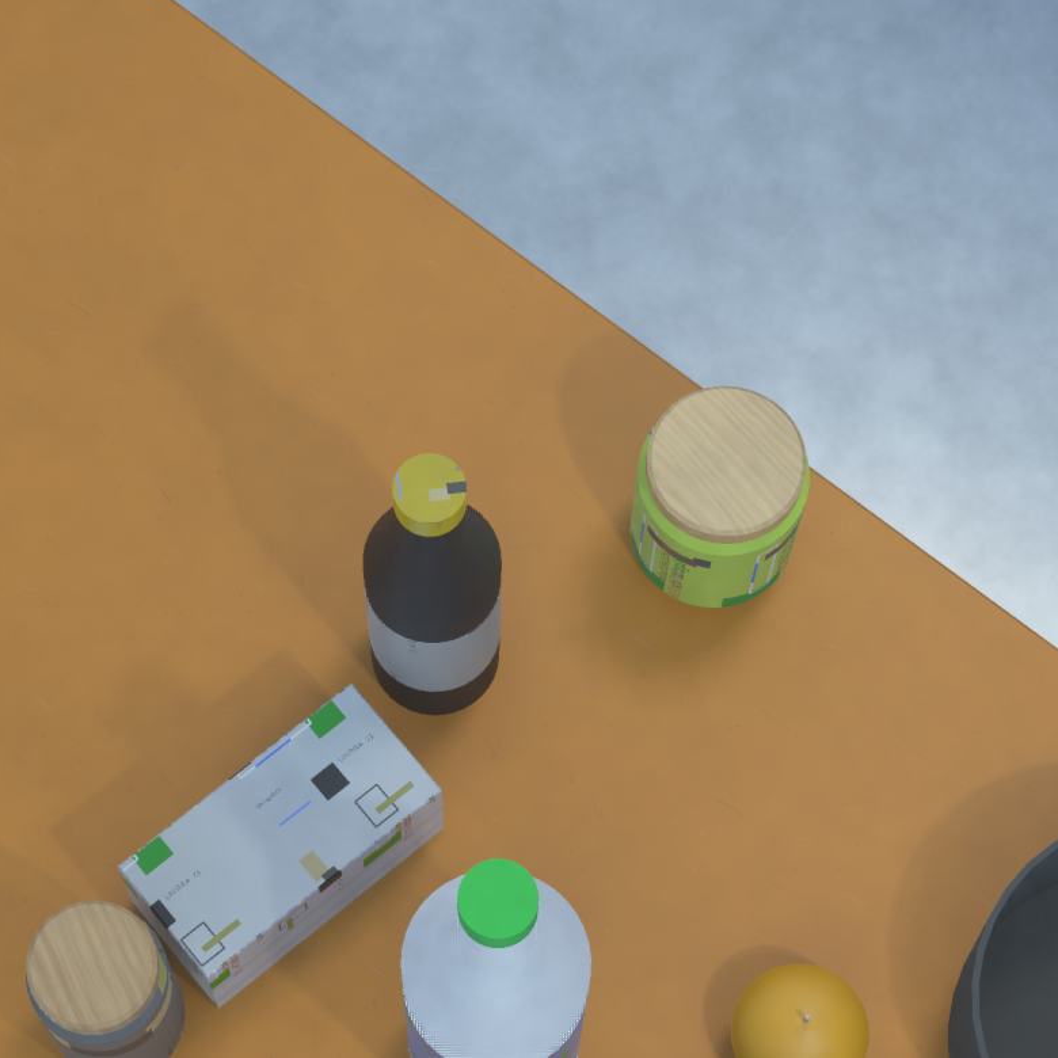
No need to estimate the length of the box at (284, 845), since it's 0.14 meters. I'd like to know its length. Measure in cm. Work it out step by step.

True span = 14.0 cm (from the question)
No estimate is needed, so the answer is 14.0 cm.
